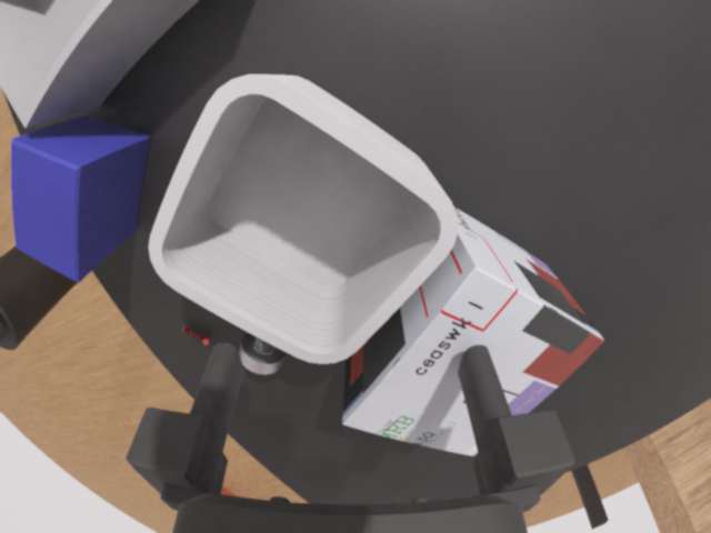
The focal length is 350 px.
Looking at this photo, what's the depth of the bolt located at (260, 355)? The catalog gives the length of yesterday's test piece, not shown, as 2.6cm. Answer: Roughly 21.3cm.
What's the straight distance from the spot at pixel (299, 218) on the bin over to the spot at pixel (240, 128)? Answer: Around 6cm.
